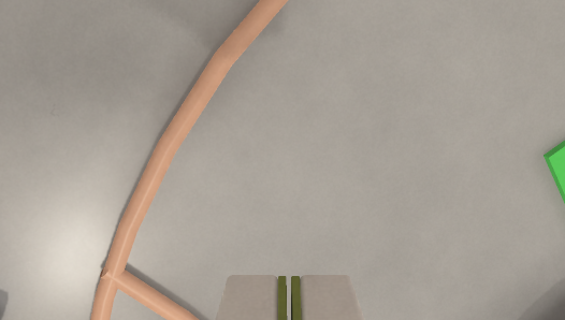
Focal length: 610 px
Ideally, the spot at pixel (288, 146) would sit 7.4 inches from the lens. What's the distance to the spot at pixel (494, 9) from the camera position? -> The depth of the spot at pixel (494, 9) is 8.1 inches.
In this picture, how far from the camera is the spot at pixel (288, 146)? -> Along the camera's viewing axis, the spot at pixel (288, 146) is 8 inches out.
